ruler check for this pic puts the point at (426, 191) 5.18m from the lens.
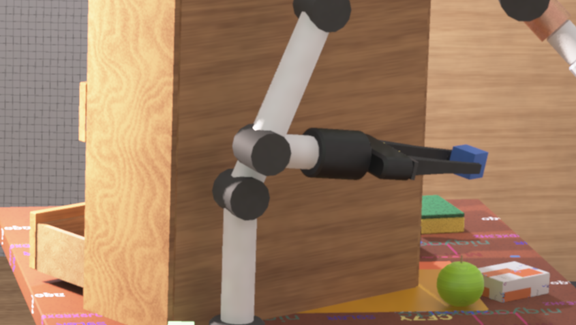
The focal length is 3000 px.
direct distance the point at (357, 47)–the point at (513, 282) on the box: 0.34m.
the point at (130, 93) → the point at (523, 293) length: 0.55m.
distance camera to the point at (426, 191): 5.18m.
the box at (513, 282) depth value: 3.5m.
